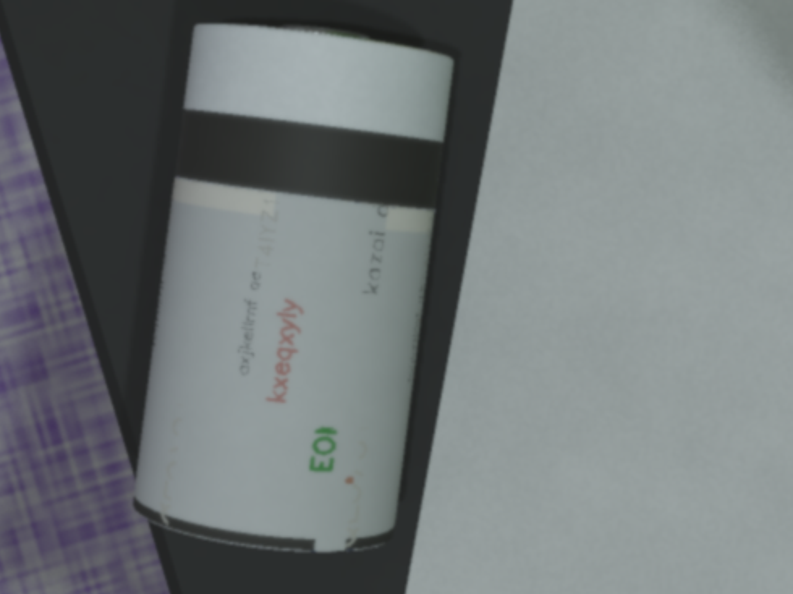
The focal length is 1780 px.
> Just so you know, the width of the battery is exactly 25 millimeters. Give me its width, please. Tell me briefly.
25 millimeters
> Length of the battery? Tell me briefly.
48 millimeters.
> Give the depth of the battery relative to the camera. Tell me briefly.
165 millimeters from the camera.
